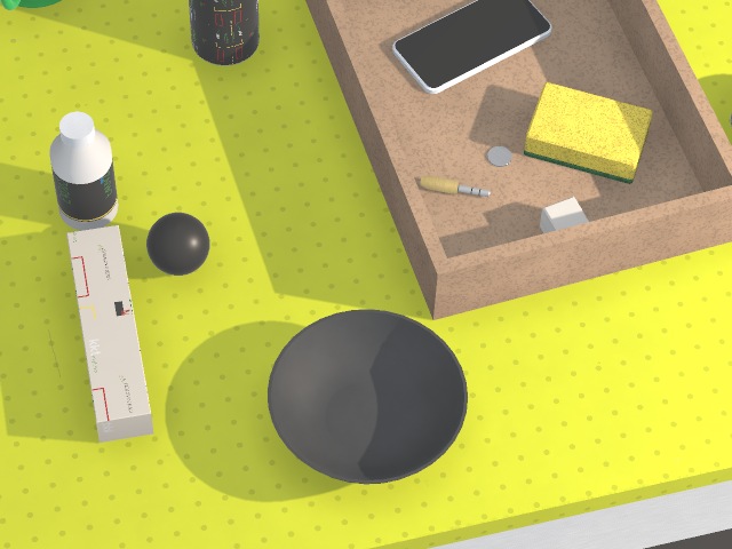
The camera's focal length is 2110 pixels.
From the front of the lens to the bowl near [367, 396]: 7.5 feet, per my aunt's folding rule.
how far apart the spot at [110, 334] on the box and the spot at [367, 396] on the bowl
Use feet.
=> 0.9 feet
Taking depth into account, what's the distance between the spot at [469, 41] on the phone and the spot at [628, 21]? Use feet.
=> 0.6 feet
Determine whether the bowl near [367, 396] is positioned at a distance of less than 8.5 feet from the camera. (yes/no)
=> Yes
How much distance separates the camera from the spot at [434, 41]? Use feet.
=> 8.4 feet
